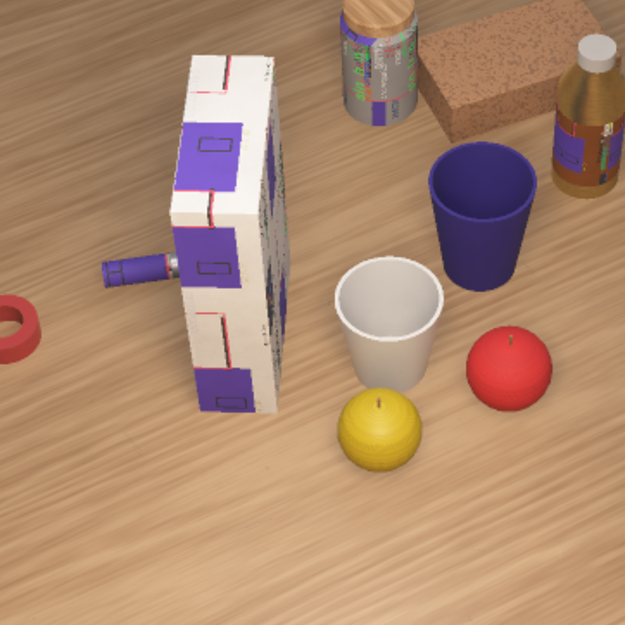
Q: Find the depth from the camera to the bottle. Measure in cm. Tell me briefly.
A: Roughly 154 centimetres from the viewpoint.
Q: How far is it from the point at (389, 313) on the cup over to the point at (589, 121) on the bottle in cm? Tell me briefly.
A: roughly 22 centimetres
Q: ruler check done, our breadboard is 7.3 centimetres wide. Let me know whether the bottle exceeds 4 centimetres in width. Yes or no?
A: Yes
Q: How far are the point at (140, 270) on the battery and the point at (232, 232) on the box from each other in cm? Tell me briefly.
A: Looks like 25 centimetres.
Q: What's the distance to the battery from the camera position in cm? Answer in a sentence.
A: It's about 154 centimetres away.
